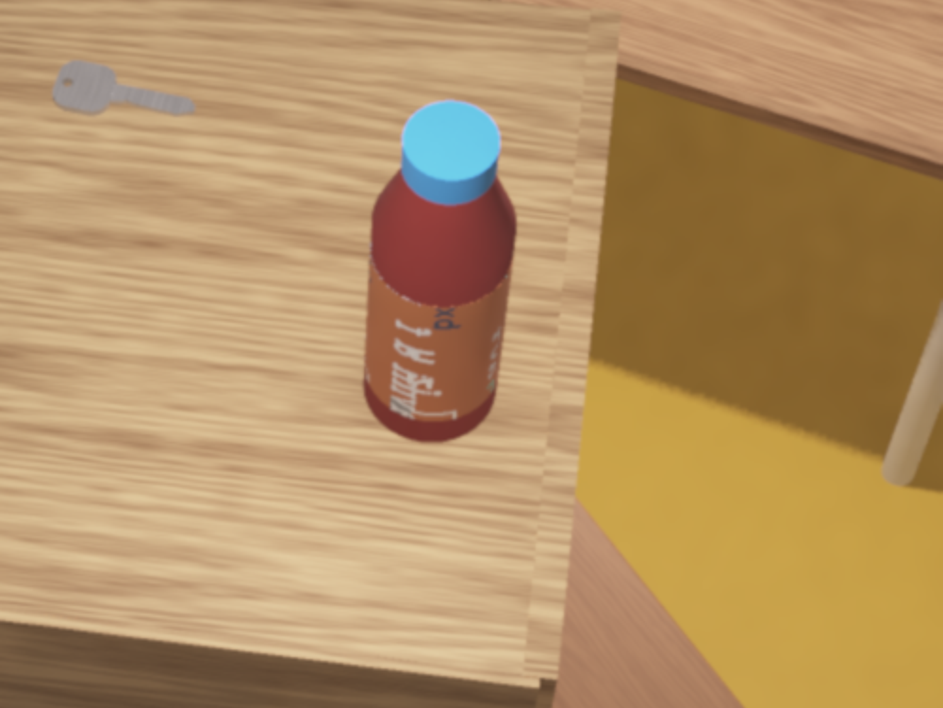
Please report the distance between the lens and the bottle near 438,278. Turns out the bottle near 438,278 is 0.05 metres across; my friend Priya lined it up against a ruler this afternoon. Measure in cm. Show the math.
True span ≈ 5.0 cm (given)
Edge pixels: (370, 267), (509, 277)
Apparent span = √((509 − 370)² + (277 − 267)²) = 139 px
Focal length ≈ 2900 px
Depth = focal length × true span / apparent span = 2900 × 5.0 / 139 = 104.3 cm
